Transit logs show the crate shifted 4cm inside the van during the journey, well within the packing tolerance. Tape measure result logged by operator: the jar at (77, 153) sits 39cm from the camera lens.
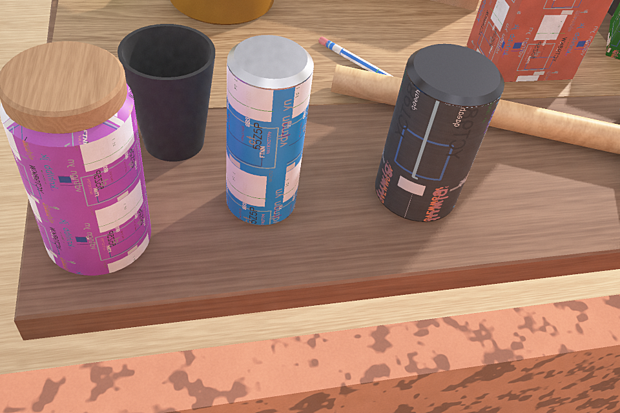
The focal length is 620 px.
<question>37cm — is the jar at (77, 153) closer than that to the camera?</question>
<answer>No</answer>
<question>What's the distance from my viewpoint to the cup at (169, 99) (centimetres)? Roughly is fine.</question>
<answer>52cm</answer>
